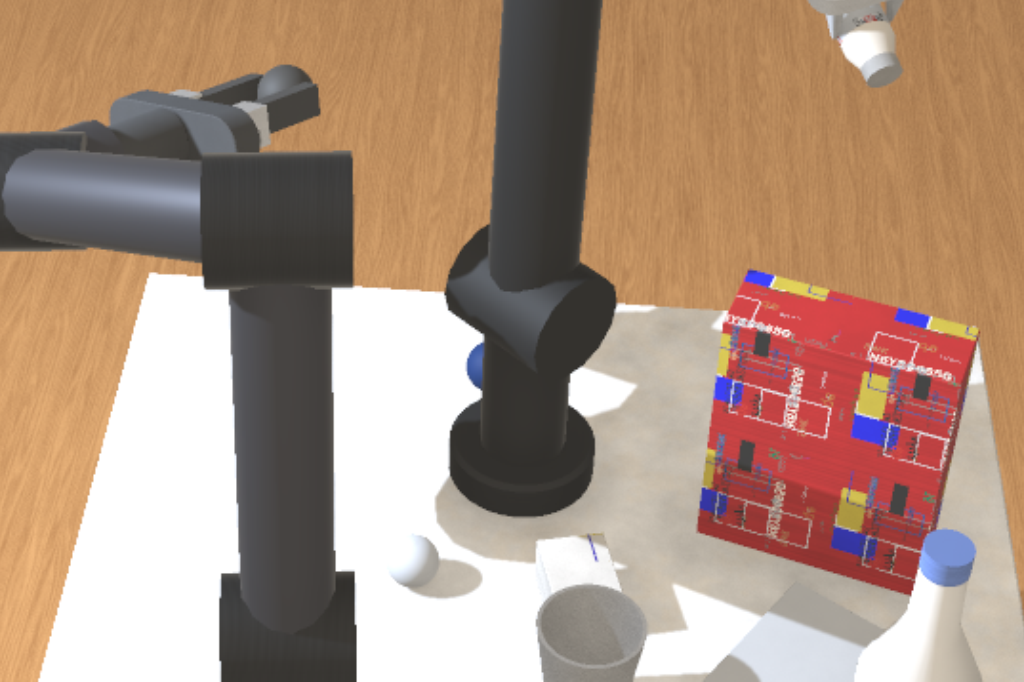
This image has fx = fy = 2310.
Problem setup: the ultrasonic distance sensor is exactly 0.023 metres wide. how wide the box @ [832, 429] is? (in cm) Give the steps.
Depth ~ 165.4 cm
Edge pixels: (714, 402), (950, 463)
Size in pixels = sqrt((950 - 714)**2 + (463 - 402)**2) = 244 px
True size = depth * size in pixels / focal length = 165.4 * 244 / 2310 = 17.5 cm
